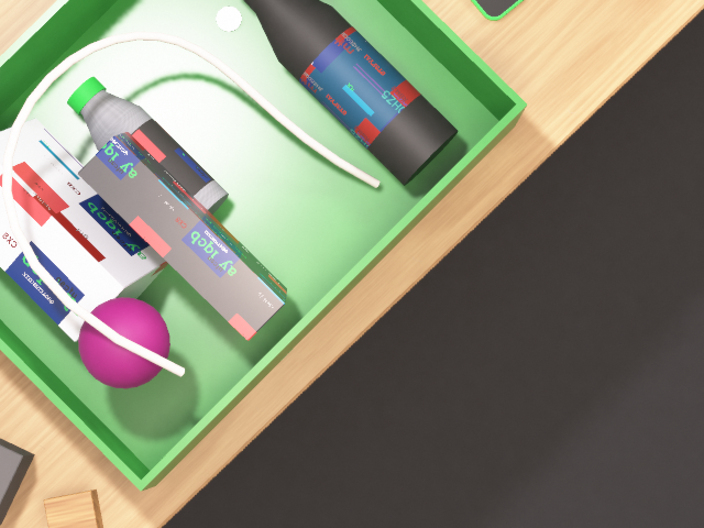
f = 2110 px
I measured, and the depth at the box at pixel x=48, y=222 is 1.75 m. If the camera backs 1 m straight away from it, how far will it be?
2.75 m
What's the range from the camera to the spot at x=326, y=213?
about 1.88 m
